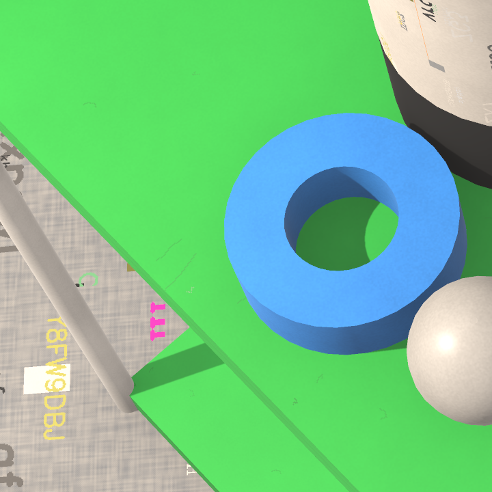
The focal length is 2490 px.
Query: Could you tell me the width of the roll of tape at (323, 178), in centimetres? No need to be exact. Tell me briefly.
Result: The roll of tape at (323, 178) measures 6 centimeters across.
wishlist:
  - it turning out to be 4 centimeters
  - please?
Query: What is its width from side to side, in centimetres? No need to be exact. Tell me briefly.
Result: Measured across, the roll of tape at (323, 178) comes to 6 centimeters.
